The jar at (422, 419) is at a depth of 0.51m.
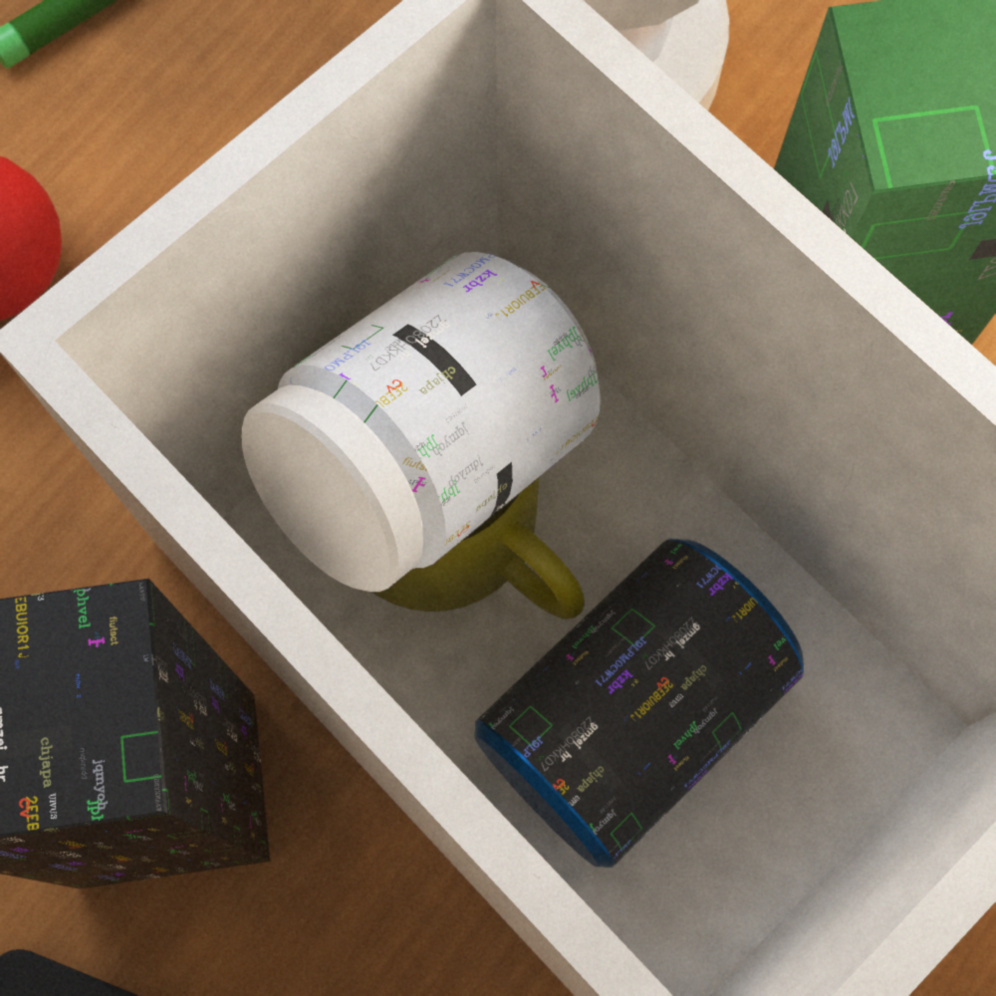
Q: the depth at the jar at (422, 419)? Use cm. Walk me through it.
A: Depth = 51.0 cm (as stated)
There's nothing to calculate: the depth is 51.0 cm.
